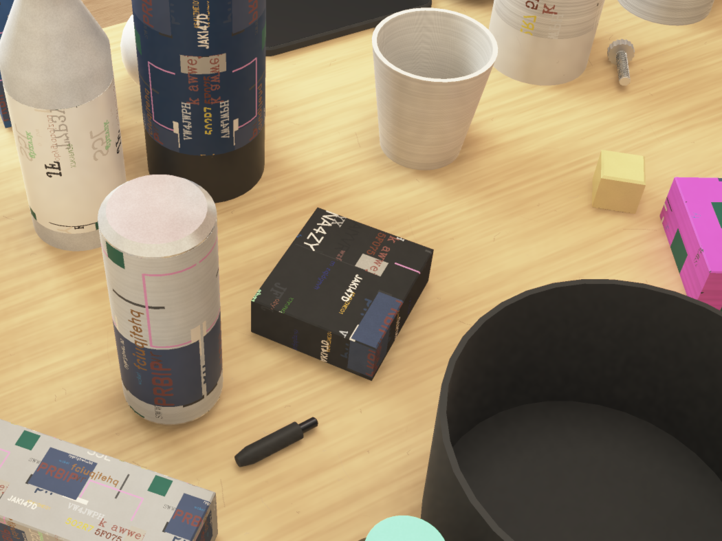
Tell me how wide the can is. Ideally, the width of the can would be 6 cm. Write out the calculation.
Distance ≈ 49.9 cm
Endpoints: (109, 301), (219, 297)
Size in pixels = √((219 − 109)² + (301 − 297)²) = 110 px
Focal length ≈ 1070 px
Physical size = distance × size in pixels ÷ focal length = 49.9 × 110 ÷ 1070 = 5.1 cm
